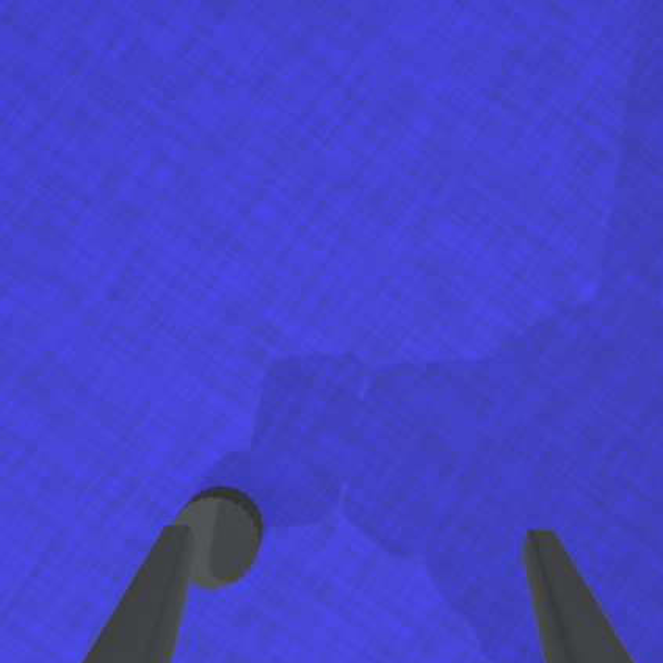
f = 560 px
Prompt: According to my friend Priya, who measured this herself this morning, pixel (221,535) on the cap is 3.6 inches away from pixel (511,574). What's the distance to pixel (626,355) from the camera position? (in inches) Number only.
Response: 7.1

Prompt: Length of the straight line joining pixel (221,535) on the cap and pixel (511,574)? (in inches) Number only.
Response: 3.6

